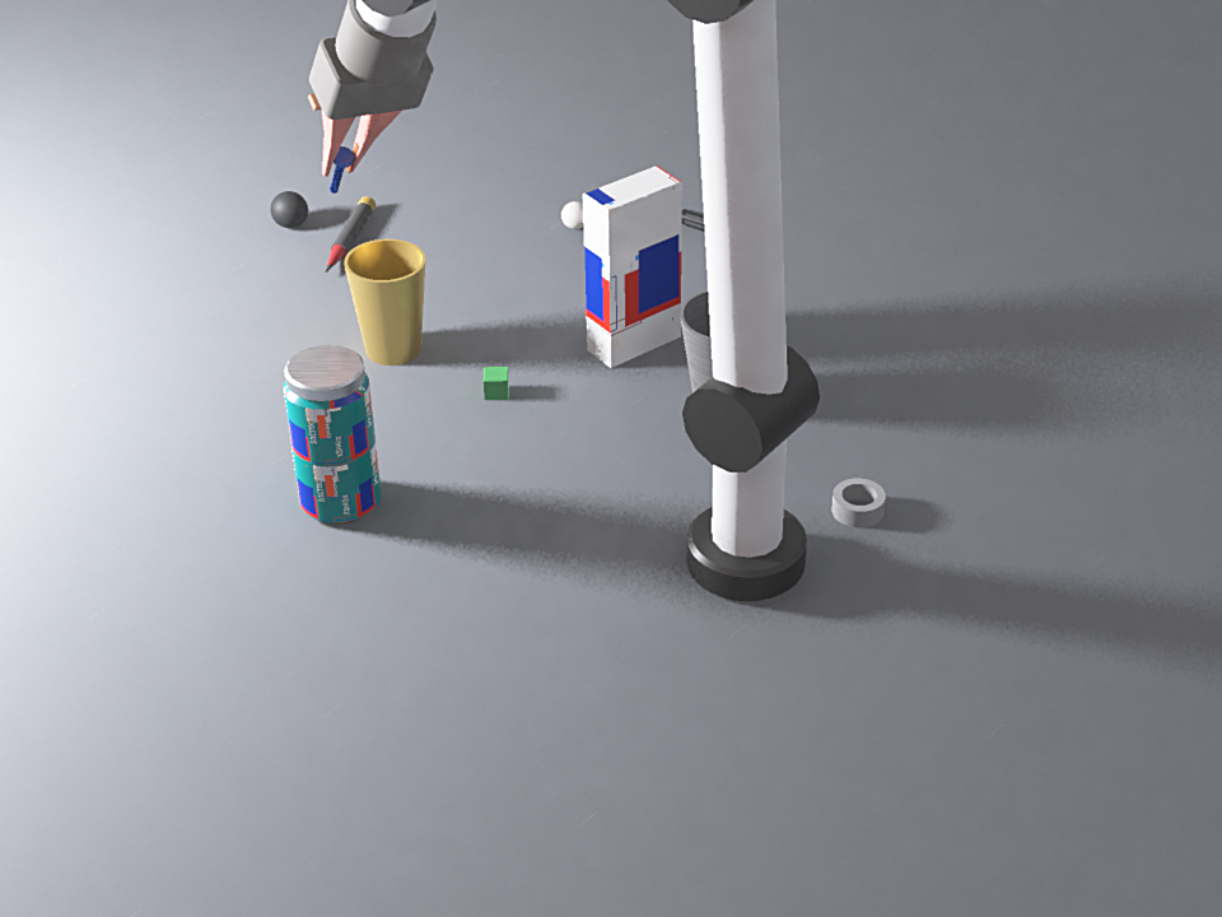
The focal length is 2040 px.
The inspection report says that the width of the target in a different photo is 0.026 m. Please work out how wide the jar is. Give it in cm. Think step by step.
Depth: about 176.5 cm
Edge pixels: (290, 438), (372, 429)
Span in pixels = sqrt((372 - 290)^2 + (438 - 429)^2) = 82 px
True span = depth * span in pixels / focal length = 176.5 * 82 / 2040 = 7.1 cm
